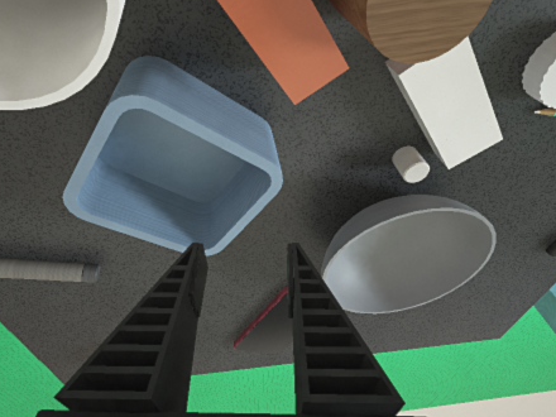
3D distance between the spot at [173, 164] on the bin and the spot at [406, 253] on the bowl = 25.2 cm.
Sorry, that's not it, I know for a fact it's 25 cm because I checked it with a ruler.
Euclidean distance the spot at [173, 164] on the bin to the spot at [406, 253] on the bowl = 25 cm.
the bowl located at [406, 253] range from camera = 35.8 cm.
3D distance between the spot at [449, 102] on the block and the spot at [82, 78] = 21 cm.
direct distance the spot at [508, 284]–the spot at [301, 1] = 46.5 cm.
